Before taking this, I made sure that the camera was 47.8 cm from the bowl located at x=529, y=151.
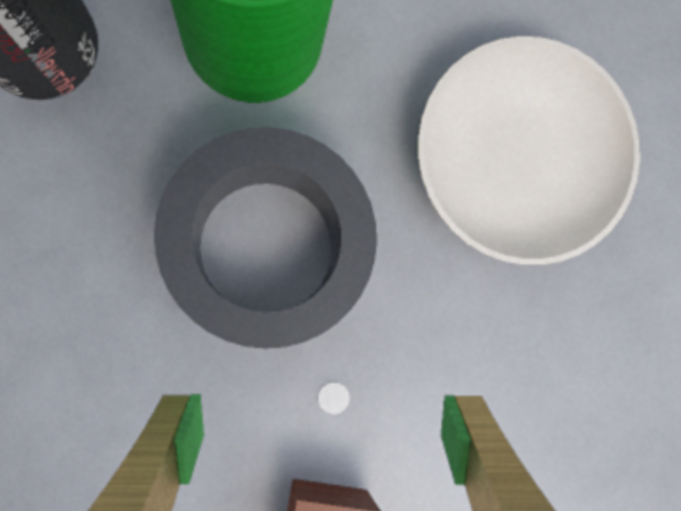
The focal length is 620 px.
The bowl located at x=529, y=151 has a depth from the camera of 47.8 cm.
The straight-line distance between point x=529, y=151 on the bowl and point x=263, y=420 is 28.2 cm.
